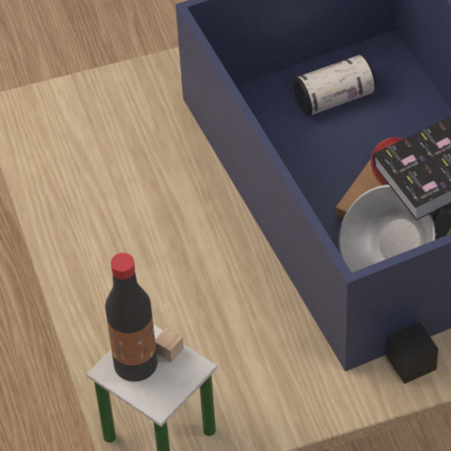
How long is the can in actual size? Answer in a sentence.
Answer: The longest visible dimension of the can is 13 cm.
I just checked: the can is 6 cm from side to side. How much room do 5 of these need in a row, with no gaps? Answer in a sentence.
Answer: That comes to 30 cm.
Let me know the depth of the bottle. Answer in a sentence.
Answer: The distance from the camera to the bottle is 230 cm.
